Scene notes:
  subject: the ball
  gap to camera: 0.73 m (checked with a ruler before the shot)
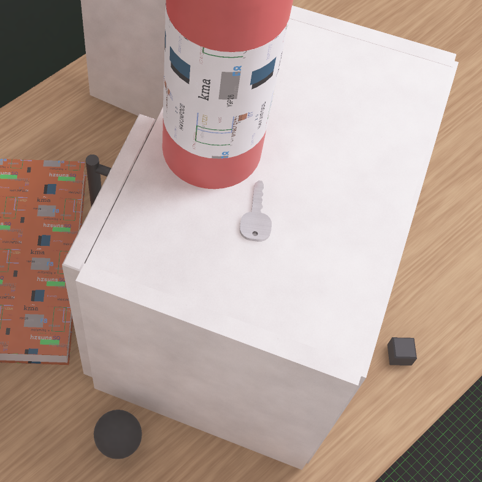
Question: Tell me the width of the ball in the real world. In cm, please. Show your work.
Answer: Distance ≈ 73.0 cm (as stated)
Edge pixels: (94, 434), (141, 434)
Size in the image = 141 - 94 = 47 px
Focal length ≈ 840 px
Real size = distance · size in the image / focal length = 73.0 · 47 / 840 = 4.1 cm
